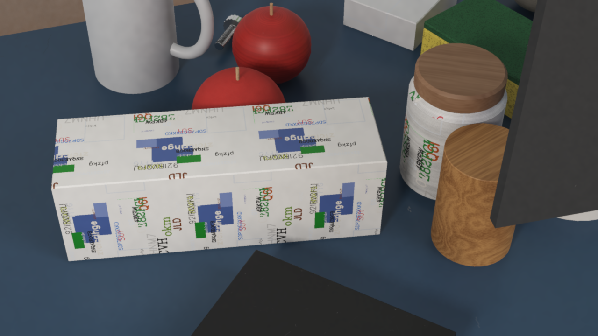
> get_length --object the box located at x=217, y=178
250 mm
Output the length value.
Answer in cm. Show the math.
Real size = 25.0 cm (as stated)
So the length is 25.0 cm.
